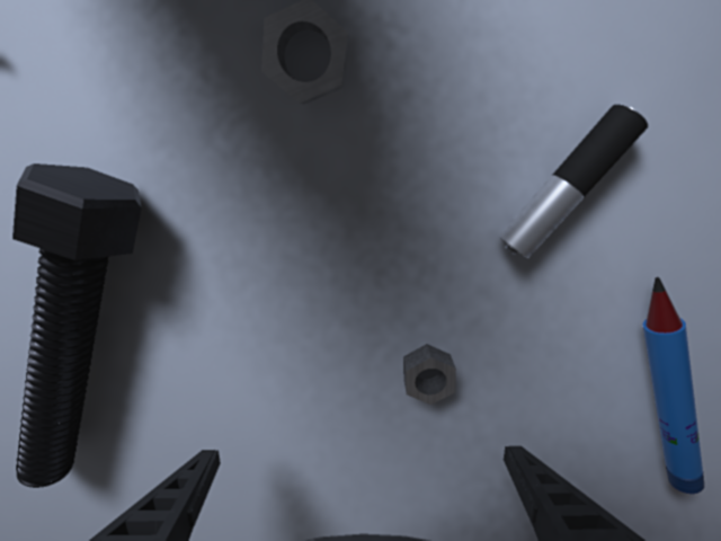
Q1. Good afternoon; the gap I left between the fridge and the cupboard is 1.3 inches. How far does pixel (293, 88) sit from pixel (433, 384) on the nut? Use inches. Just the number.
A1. 3.9

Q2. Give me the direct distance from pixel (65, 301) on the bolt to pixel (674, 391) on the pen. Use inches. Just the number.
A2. 7.2

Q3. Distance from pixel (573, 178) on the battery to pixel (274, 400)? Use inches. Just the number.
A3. 4.6

